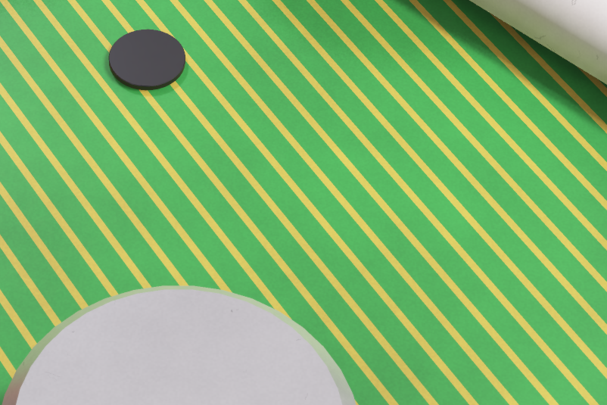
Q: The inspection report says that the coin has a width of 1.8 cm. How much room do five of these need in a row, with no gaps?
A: 9 cm.
